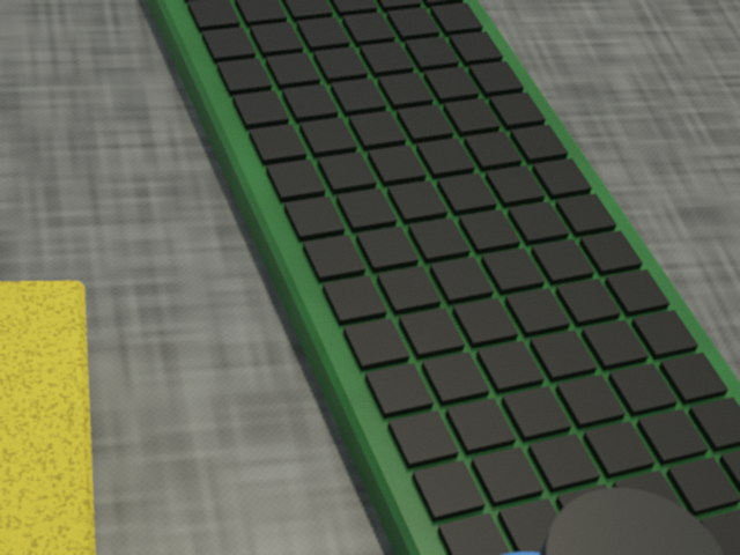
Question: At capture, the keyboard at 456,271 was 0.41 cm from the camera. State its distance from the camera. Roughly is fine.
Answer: I think there's been a mix-up: it looks like 47 cm, not 0.41 cm.

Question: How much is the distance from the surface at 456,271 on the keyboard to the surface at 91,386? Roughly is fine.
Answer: 12 cm

